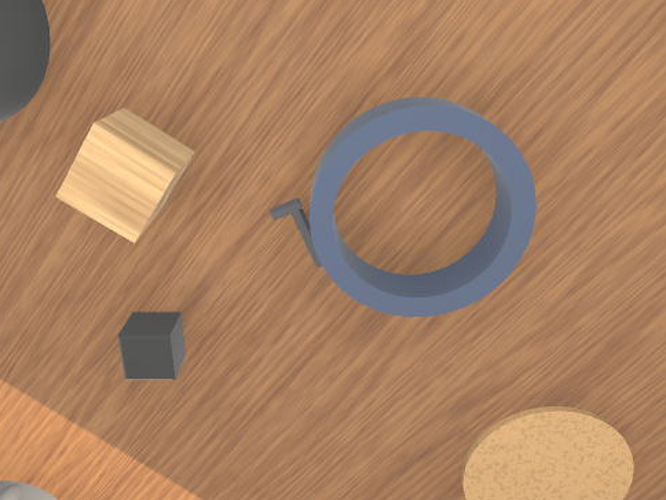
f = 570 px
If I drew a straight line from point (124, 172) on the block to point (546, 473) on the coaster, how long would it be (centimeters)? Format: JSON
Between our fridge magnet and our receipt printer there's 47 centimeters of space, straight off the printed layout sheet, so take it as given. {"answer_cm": 27.6}
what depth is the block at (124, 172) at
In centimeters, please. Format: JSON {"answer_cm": 22.2}
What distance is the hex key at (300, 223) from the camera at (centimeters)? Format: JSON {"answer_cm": 26.4}
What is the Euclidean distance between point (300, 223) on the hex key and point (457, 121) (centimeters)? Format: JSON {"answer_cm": 8.4}
